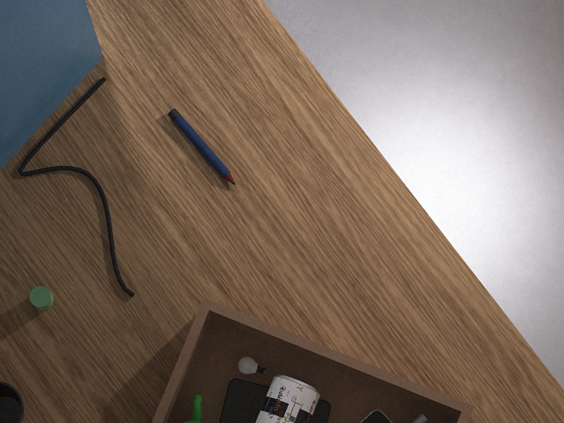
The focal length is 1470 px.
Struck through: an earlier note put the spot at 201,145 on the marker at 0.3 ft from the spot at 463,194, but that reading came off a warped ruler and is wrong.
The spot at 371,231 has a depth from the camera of 6.7 ft.
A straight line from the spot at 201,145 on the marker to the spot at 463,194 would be 2.9 ft long.
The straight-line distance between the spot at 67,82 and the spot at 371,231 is 1.5 ft.
